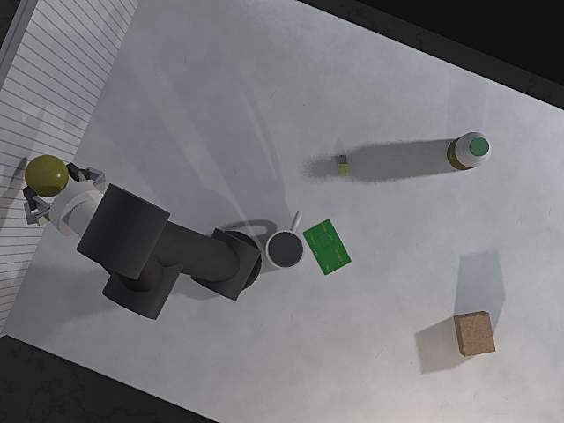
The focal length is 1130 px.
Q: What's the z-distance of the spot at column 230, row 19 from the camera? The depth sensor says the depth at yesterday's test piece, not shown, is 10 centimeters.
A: ~201 centimeters.
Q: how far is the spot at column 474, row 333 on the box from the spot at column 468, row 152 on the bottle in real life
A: ~32 centimeters.
